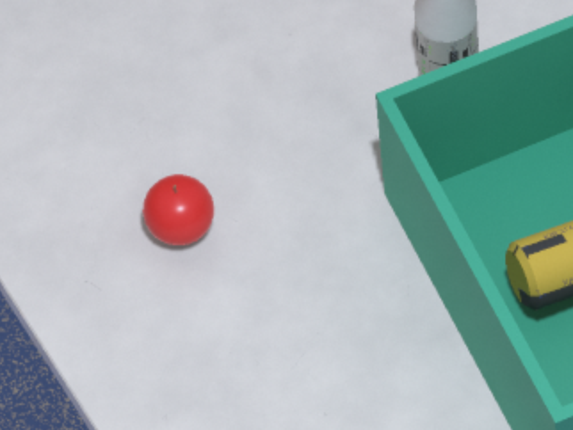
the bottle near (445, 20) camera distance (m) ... 3.8
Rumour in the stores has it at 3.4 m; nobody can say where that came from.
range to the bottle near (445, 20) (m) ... 3.8
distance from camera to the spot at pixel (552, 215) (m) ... 3.82
